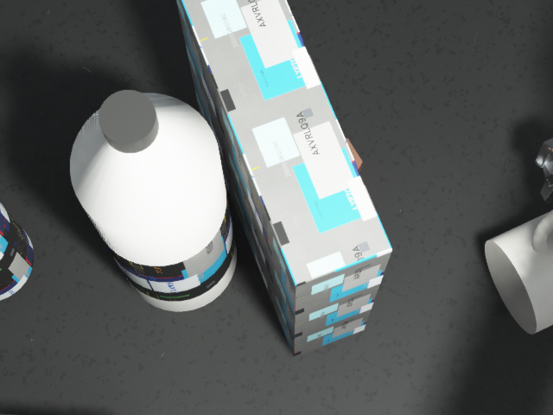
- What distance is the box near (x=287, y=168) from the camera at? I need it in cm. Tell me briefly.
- Maybe 66 centimetres.
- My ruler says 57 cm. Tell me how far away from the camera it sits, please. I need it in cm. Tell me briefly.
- Depth: 57 centimetres.
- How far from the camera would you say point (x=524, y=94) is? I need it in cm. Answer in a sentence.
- It's 81.9 centimetres away.
